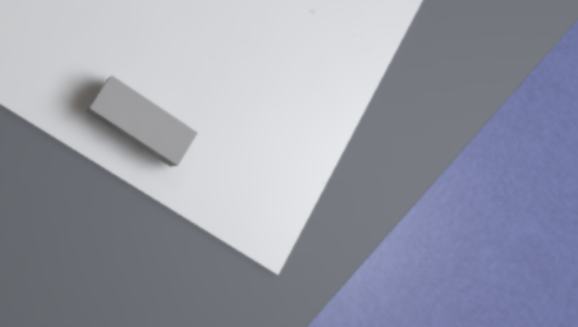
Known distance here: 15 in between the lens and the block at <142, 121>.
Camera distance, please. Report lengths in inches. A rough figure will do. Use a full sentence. The block at <142, 121> has a depth from the camera of 15 in.
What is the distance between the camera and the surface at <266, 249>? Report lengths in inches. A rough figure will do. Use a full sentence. The surface at <266, 249> has a depth from the camera of 17 in.
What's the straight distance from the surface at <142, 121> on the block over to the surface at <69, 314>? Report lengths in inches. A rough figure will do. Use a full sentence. From the surface at <142, 121> on the block to the surface at <69, 314> it is 5 in.
